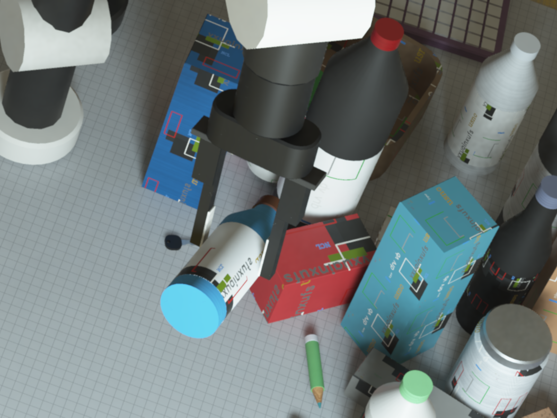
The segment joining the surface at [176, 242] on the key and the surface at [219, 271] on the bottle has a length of 0.5 meters.
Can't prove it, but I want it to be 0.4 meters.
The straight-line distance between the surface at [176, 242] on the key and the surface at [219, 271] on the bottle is 0.5 meters.
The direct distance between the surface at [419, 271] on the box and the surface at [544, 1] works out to 1.8 meters.
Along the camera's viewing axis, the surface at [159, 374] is 2.5 meters out.
